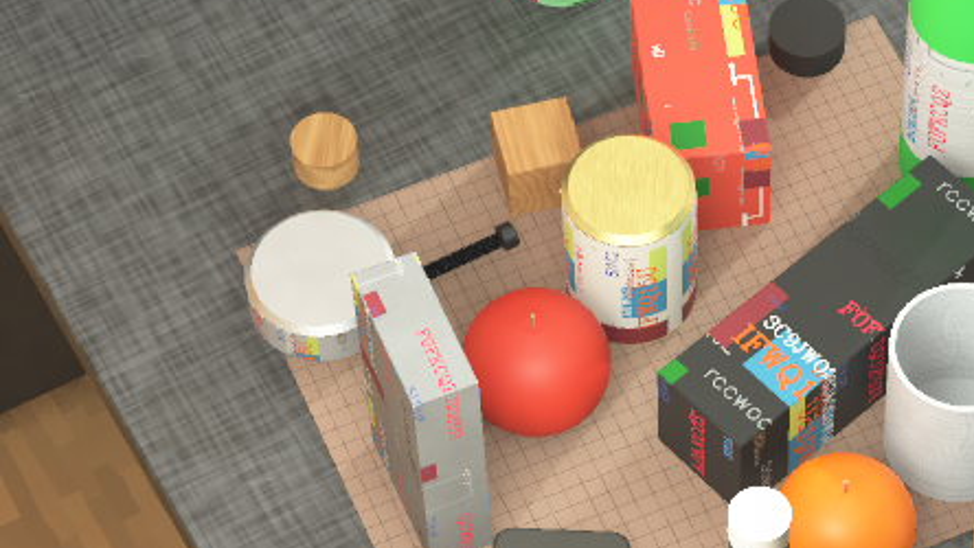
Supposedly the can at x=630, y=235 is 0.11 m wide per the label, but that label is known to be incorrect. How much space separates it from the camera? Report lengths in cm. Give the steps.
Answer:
Actual size: about 7.1 cm
Edges: (565, 240), (694, 237)
Size in pixels = sqrt((694 - 565)^2 + (240 - 237)^2) = 129 px
Focal length: about 4200 px
Distance from the camera = focal length * actual size / size in pixels = 4200 * 7.1 / 129 = 231.2 cm
